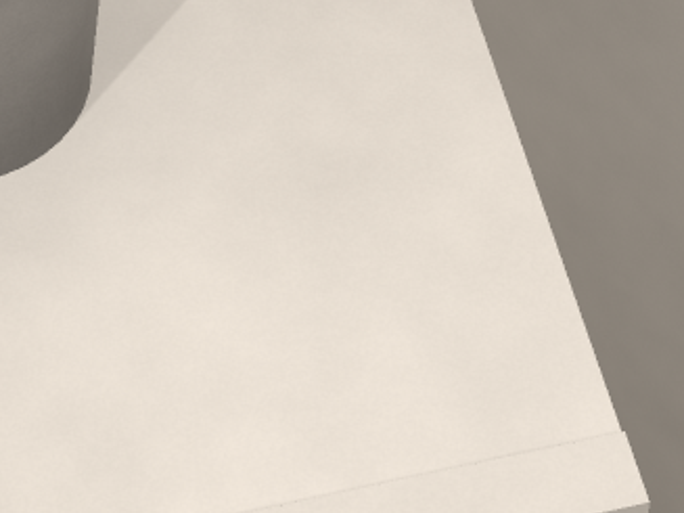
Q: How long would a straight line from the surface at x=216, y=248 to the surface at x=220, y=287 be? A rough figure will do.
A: 0.01 m
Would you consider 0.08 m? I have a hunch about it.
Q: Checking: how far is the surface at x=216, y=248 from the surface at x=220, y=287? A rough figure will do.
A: 0.01 m
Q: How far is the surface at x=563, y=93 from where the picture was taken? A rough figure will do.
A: 0.93 m
